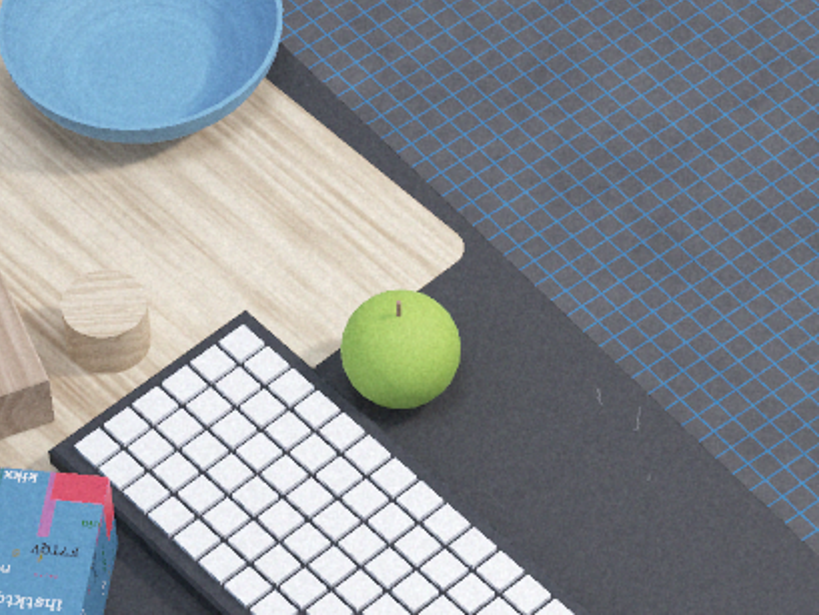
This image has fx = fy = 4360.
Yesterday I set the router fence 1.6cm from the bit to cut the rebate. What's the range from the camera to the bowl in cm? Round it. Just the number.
235
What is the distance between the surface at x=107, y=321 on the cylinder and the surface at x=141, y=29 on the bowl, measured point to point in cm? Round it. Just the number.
22
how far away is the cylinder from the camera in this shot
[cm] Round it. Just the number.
219
